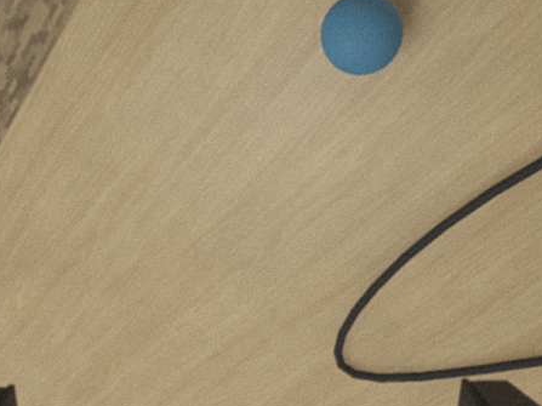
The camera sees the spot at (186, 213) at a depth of 41.9 centimetres.
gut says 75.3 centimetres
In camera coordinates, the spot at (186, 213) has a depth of 41.9 centimetres.
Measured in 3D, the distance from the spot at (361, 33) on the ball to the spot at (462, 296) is 19.1 centimetres.
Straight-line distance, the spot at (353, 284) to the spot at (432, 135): 12 centimetres.
